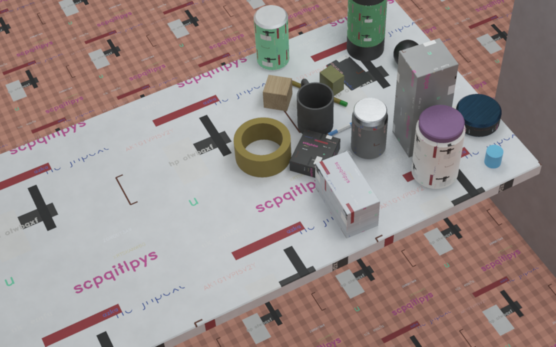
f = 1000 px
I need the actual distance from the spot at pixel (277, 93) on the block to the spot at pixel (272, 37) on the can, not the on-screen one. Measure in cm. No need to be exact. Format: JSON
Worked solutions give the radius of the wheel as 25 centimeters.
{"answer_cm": 11}

